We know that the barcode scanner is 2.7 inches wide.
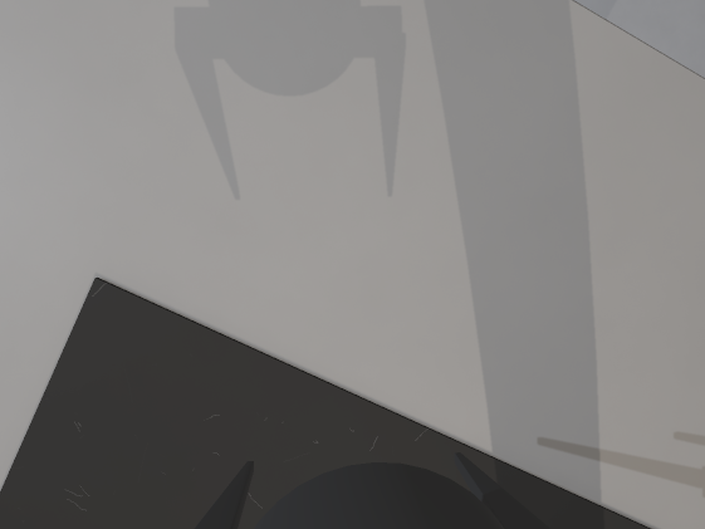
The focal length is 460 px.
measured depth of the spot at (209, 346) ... 9.6 inches.
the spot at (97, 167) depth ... 9.3 inches.
